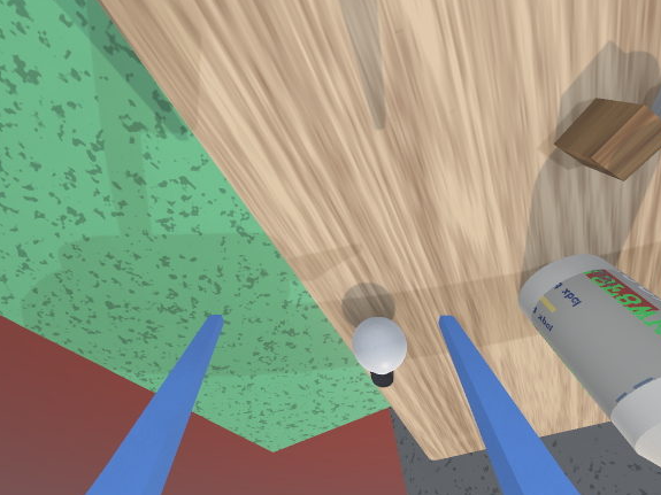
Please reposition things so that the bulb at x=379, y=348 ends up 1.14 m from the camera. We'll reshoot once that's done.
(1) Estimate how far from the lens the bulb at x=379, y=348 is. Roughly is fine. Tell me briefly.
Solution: I'd say 0.18 m.
